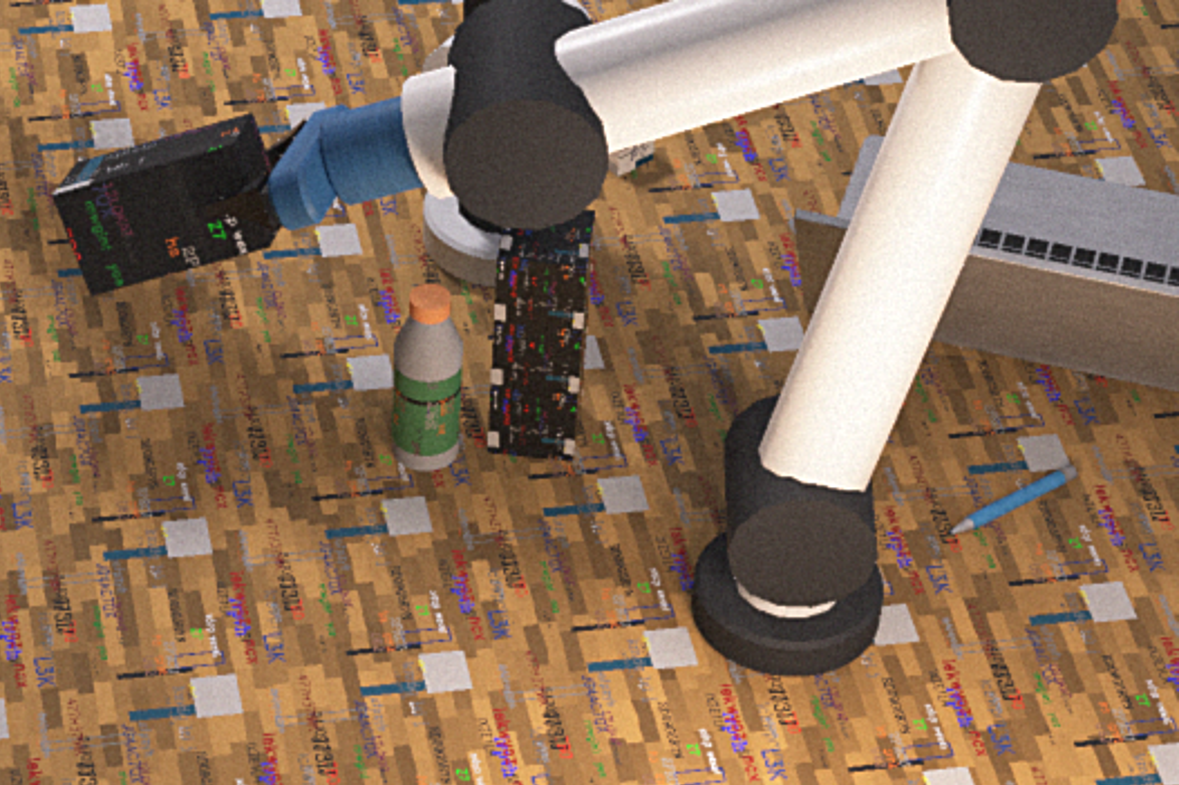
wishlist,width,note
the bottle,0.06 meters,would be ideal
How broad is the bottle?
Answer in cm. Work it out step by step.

Distance ≈ 277.5 cm
Edges: (395, 376), (460, 379)
Apparent span = √((460 − 395)² + (379 − 376)²) = 65 px
Focal length ≈ 3790 px
True span = distance × apparent span ÷ focal length = 277.5 × 65 ÷ 3790 = 4.8 cm
